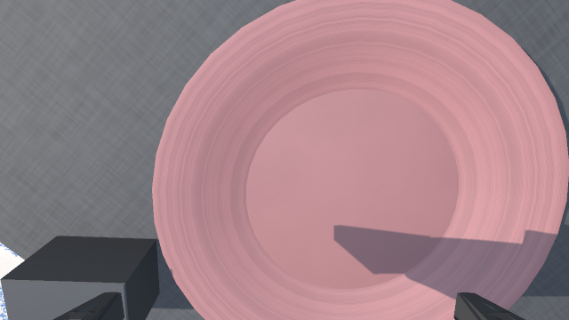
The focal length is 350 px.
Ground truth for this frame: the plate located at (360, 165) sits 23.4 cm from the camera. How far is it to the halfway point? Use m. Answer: 0.117 m
